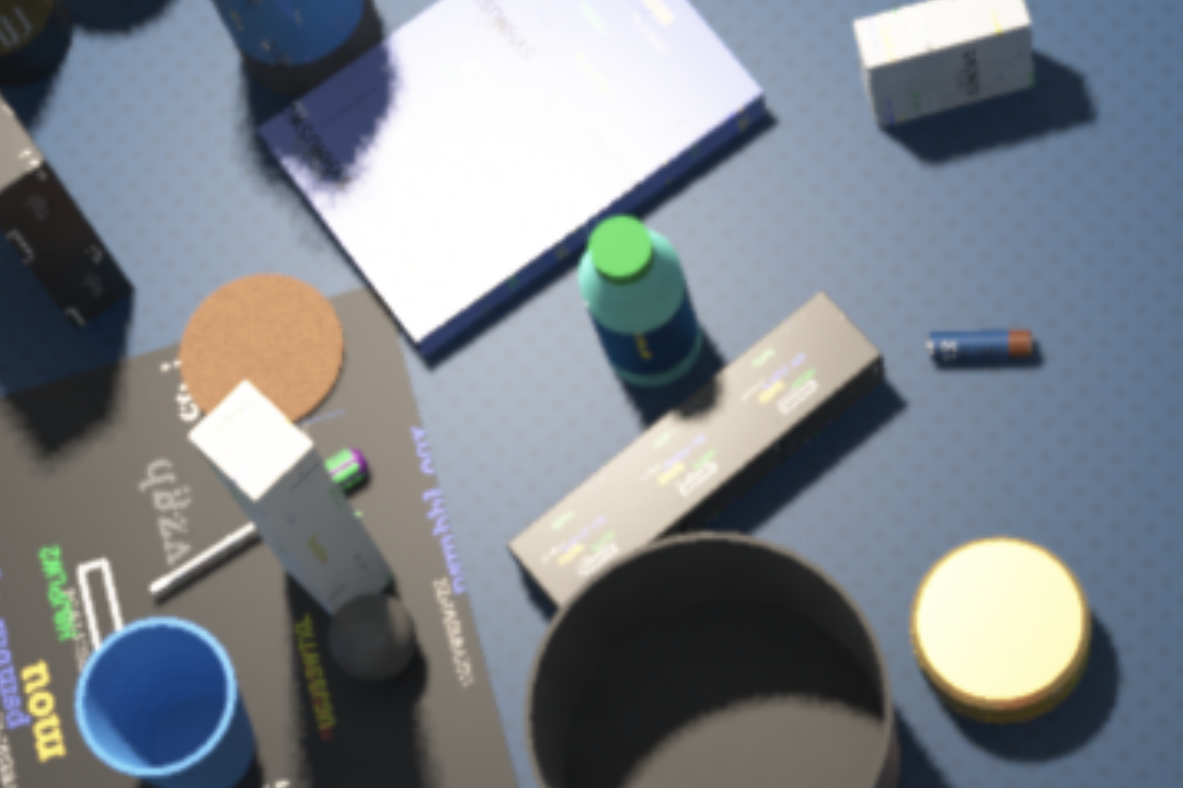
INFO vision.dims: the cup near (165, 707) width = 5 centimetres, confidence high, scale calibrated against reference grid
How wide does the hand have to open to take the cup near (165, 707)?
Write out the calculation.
Physical size = 5.0 cm (given)
Answer: 5.0 cm
